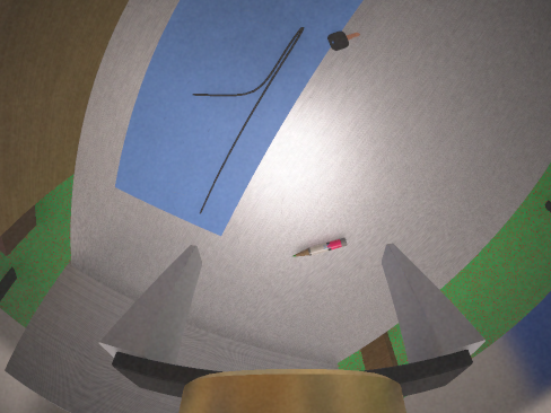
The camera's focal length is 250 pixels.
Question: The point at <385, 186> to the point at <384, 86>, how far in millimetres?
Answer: Around 164 millimeters

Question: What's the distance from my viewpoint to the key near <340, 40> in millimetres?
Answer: Around 273 millimeters

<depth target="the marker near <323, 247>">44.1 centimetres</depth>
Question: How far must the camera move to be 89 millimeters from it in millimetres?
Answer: 352 millimeters

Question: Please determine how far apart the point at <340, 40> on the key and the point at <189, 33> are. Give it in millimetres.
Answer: Around 206 millimeters

